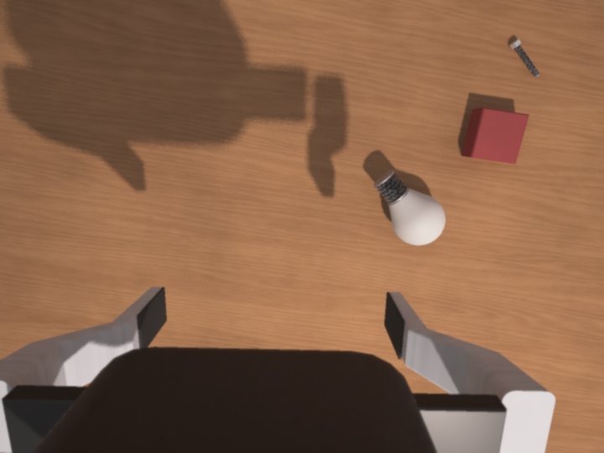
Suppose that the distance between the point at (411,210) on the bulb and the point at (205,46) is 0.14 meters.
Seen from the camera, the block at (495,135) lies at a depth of 0.2 meters.
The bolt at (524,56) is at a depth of 0.2 meters.
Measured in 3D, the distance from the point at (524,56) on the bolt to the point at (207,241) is 0.201 meters.
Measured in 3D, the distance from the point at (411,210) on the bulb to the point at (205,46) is 0.14 meters.
